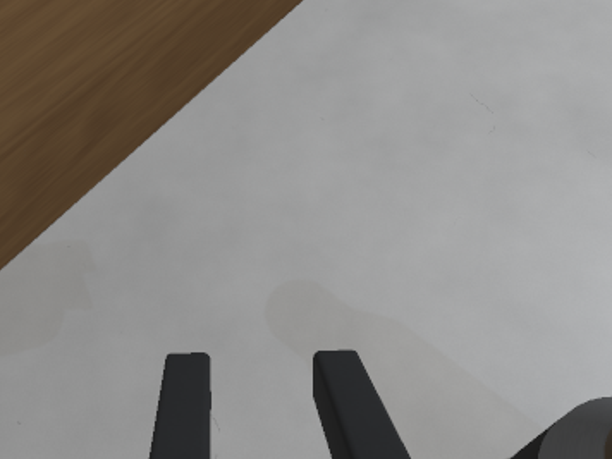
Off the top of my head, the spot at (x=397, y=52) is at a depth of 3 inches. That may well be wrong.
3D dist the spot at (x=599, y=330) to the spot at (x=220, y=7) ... 24 inches
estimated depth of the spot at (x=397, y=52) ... 14 inches
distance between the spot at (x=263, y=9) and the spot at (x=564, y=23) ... 21 inches
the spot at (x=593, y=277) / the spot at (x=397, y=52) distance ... 6 inches
